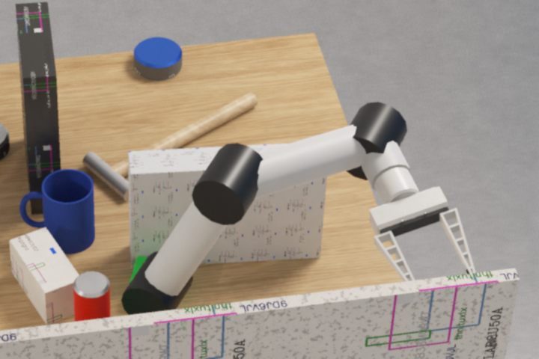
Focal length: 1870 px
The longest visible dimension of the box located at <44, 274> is 15 cm.
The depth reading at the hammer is 311 cm.
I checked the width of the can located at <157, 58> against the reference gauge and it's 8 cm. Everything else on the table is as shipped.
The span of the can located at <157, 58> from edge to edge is 8 cm.
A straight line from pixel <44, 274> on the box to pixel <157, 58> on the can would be 56 cm long.
